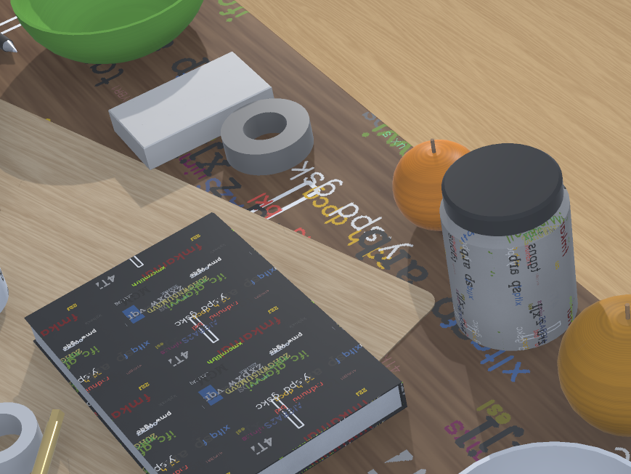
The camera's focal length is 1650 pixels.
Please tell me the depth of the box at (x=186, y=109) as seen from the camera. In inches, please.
roughly 47.3 in

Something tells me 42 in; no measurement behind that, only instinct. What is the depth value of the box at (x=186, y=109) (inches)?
roughly 47.3 in

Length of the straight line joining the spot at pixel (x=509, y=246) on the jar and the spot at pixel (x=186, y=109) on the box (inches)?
roughly 13.8 in

